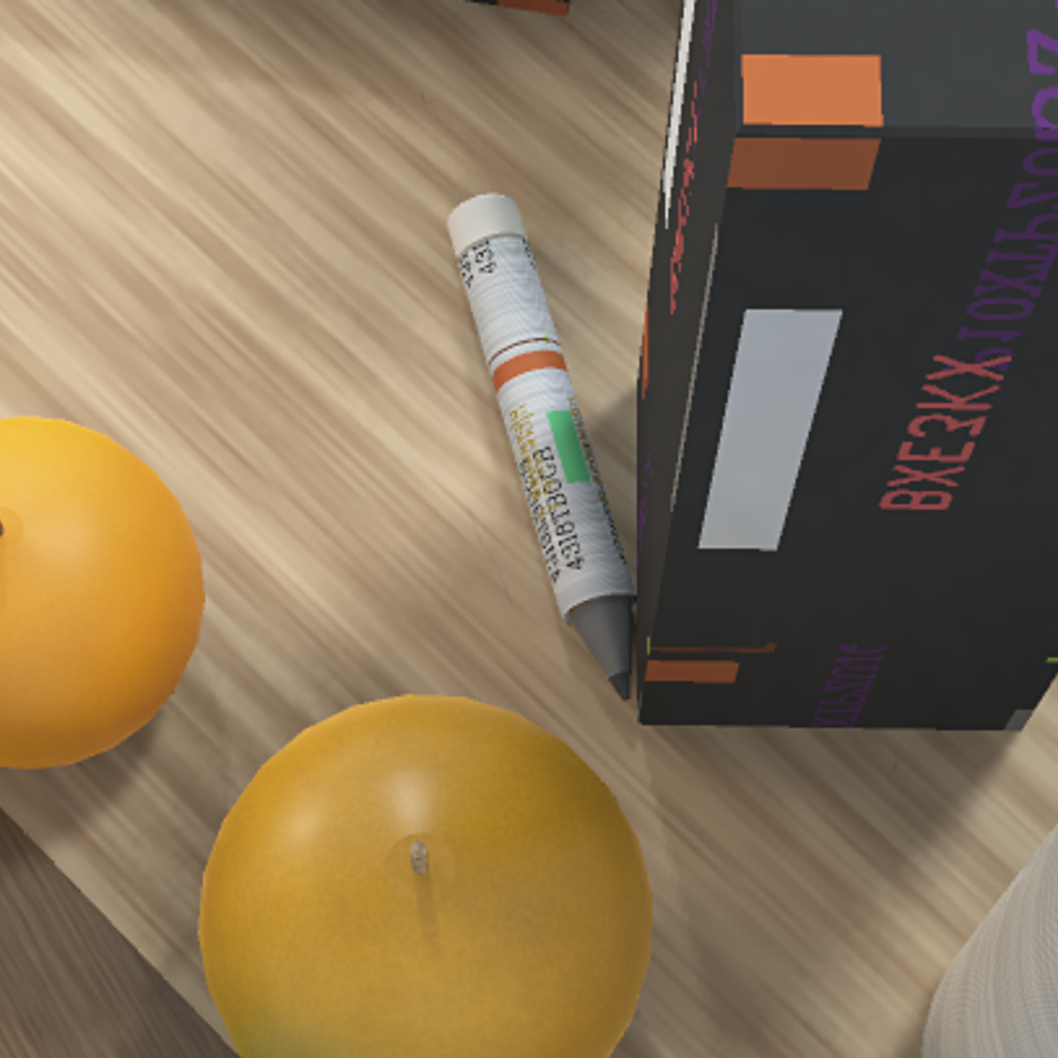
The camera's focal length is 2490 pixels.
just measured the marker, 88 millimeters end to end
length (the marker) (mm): 88
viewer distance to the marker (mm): 394
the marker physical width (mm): 12
